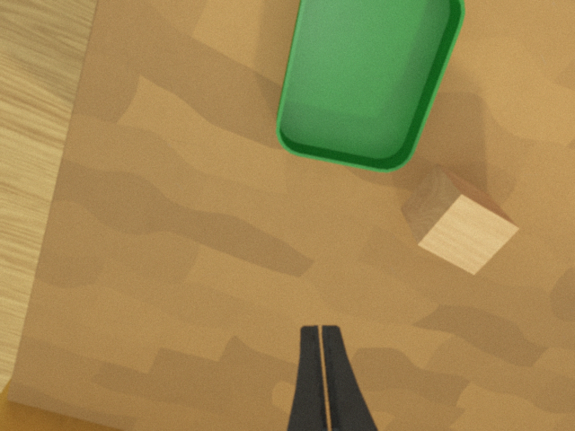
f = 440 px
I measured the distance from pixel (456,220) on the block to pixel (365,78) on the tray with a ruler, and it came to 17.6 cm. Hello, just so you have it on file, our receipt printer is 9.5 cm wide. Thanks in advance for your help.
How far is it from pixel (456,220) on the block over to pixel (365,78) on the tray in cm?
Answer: 17.6
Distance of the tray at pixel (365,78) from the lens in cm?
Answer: 45.9
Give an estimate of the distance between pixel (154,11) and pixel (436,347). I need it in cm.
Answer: 58
